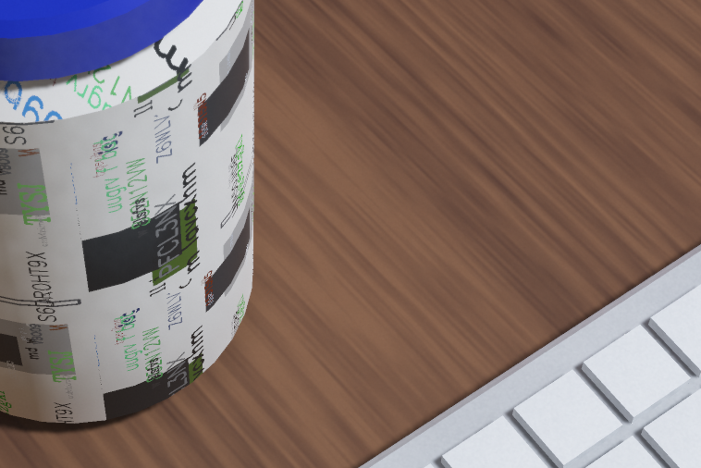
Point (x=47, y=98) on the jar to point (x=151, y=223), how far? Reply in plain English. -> Roughly 44 millimeters.
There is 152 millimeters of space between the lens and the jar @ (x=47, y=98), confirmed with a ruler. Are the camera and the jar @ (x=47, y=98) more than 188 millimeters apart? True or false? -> false
